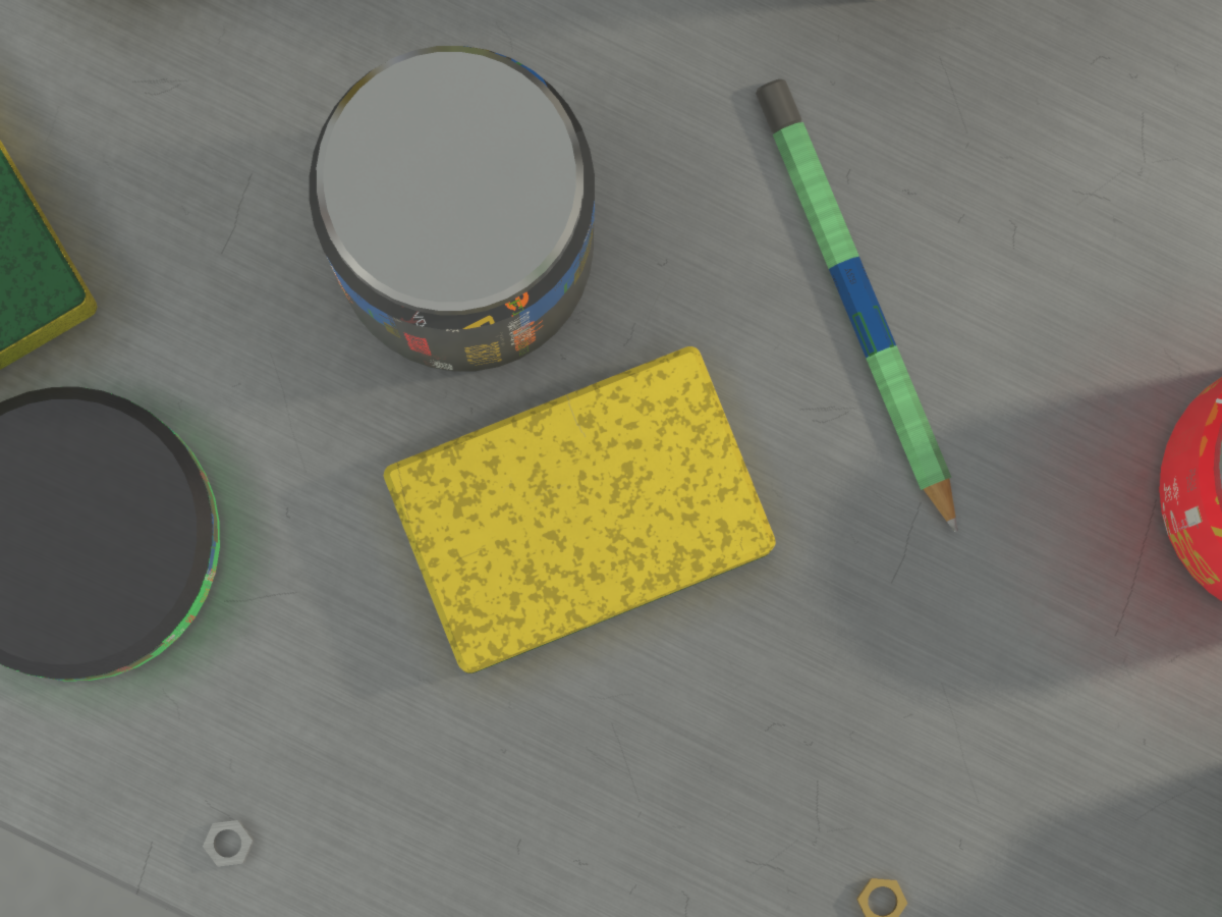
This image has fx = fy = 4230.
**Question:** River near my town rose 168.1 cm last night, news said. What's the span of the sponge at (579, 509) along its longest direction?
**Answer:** about 9.9 cm

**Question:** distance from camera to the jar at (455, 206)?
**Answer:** about 112.1 cm

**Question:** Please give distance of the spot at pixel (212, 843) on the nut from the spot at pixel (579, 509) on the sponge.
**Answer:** about 14.7 cm

